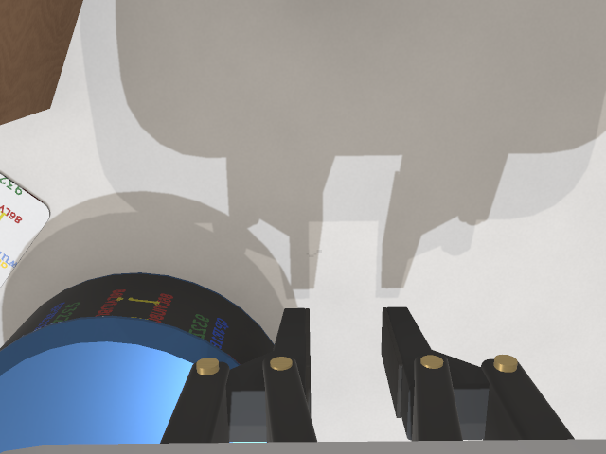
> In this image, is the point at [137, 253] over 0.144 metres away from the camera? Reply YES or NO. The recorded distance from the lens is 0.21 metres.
YES
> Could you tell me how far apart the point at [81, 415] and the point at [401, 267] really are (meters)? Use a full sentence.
A string stretched from the point at [81, 415] to the point at [401, 267] would measure 0.112 metres.
